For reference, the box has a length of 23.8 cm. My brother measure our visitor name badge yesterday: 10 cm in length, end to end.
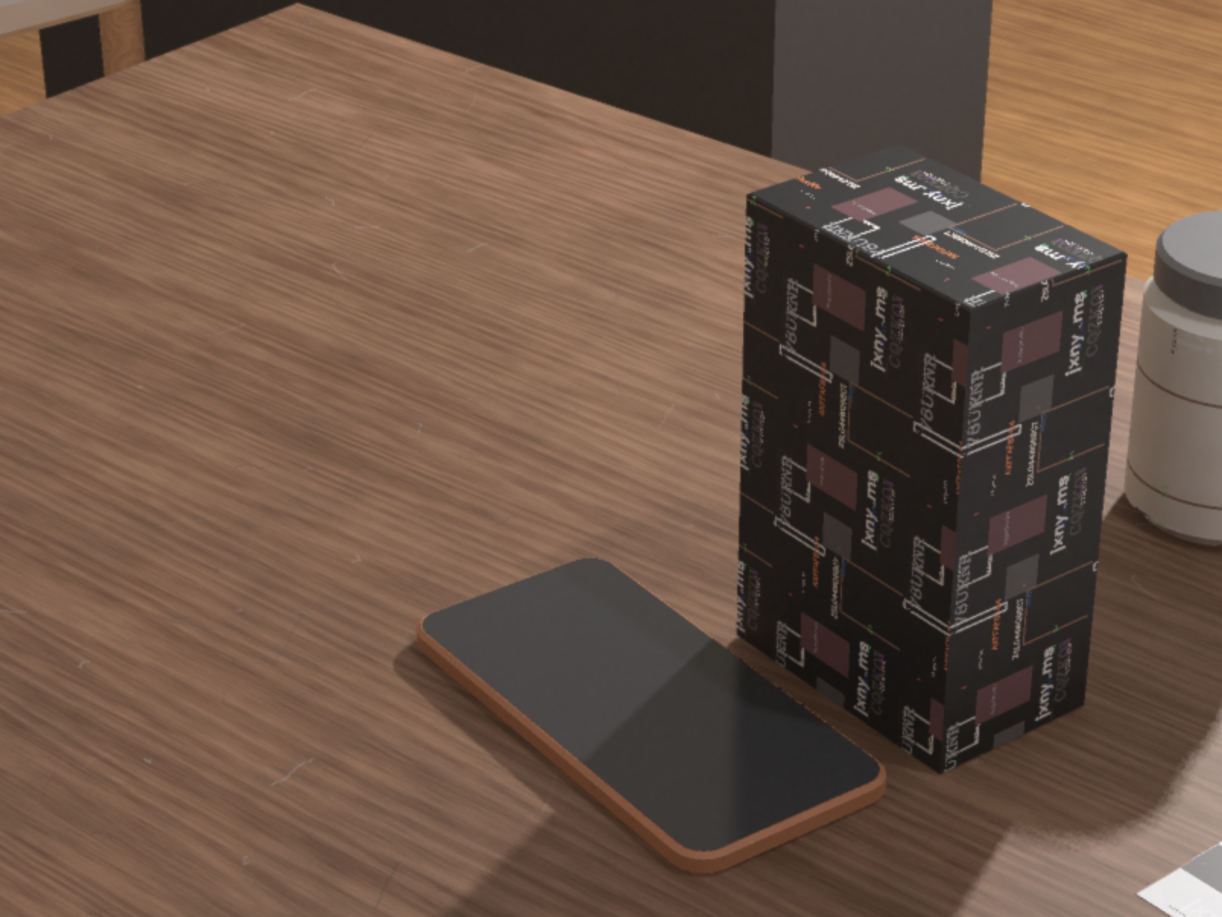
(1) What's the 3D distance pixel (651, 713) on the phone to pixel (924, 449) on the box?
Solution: 17.2 cm
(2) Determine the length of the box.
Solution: 23.8 cm
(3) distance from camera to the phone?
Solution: 122 cm
